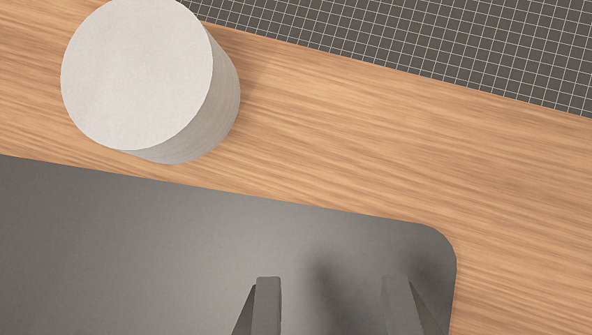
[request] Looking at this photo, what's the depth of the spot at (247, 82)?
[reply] 6.9 inches.
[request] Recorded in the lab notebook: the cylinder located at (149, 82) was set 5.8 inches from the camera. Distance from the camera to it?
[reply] 5.8 inches.
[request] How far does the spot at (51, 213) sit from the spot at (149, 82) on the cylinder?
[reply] 2.8 inches.
